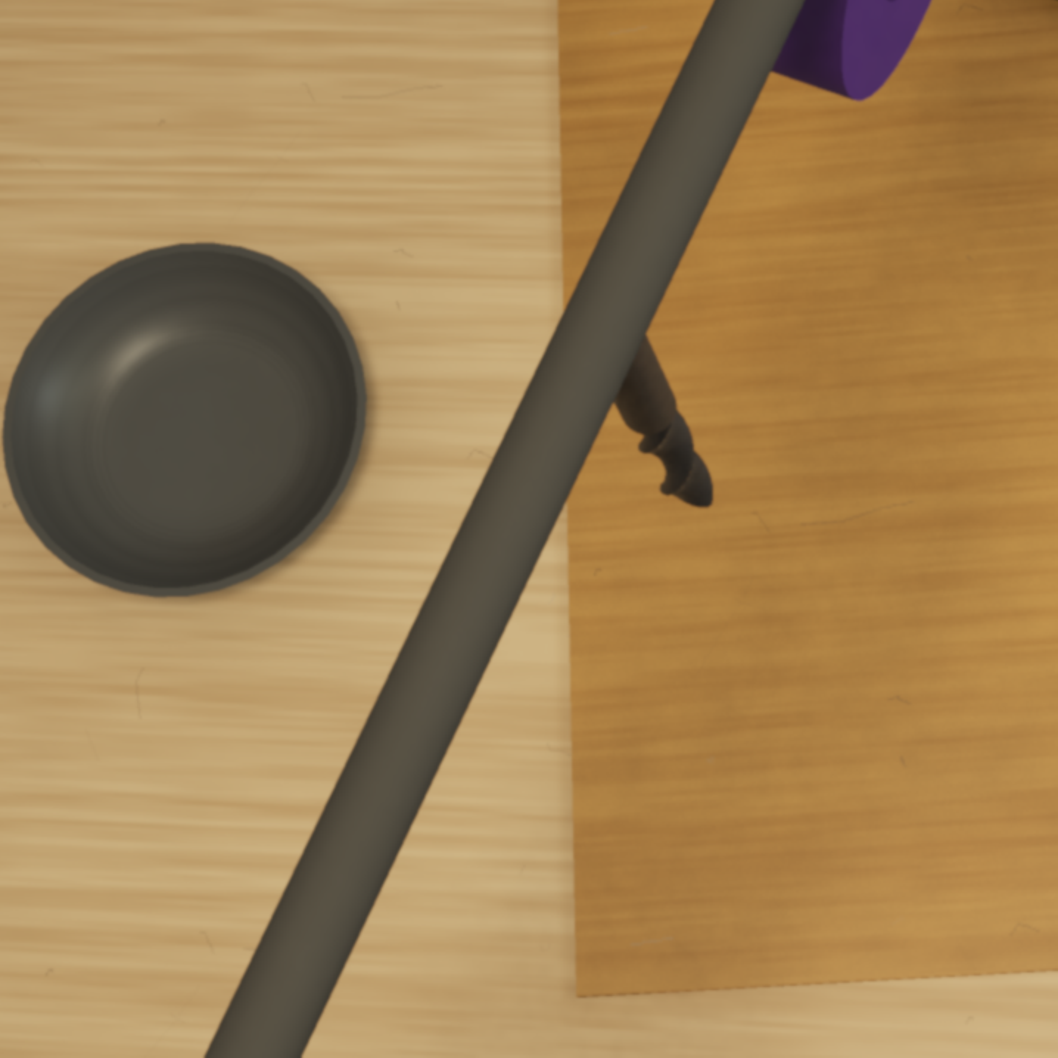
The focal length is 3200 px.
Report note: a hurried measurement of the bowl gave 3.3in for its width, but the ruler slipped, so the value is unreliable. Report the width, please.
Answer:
4.6in
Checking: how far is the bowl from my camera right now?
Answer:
40.5in
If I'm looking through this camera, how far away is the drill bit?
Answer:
22.8in
